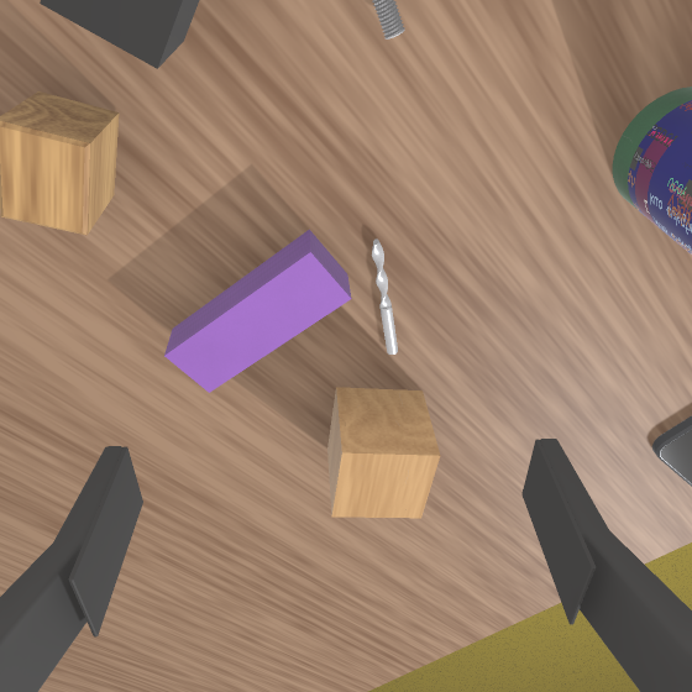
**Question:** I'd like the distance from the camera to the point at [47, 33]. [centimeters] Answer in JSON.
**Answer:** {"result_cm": 20.9}

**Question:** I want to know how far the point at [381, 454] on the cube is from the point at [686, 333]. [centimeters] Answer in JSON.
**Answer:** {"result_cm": 18.2}

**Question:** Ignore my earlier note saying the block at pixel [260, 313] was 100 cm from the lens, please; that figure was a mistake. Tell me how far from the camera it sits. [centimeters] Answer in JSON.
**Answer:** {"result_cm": 25.9}

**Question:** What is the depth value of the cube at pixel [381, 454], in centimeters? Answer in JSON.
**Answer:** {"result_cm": 28.1}

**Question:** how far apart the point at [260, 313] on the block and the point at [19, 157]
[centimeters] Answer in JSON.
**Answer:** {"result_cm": 10.9}

